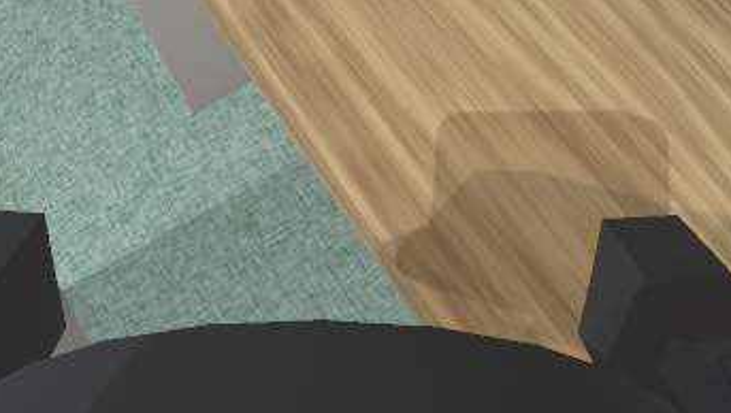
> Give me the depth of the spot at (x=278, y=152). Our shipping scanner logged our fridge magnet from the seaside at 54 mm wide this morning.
The depth is 1115 mm.
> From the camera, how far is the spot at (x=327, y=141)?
Around 163 mm.
